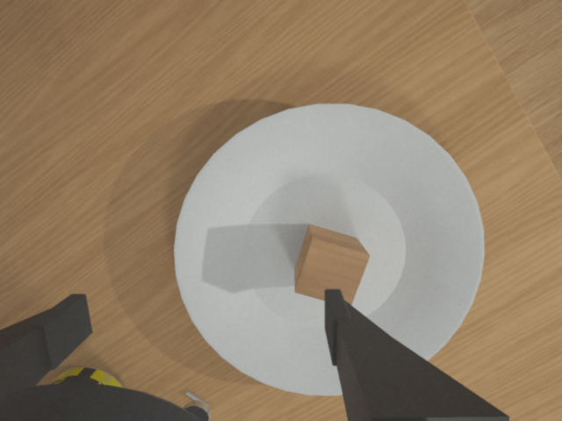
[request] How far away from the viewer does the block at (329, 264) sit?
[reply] 19 cm
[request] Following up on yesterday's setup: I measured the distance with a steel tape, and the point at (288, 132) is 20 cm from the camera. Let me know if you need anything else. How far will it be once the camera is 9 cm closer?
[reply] 11 cm
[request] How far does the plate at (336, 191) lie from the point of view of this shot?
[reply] 22 cm
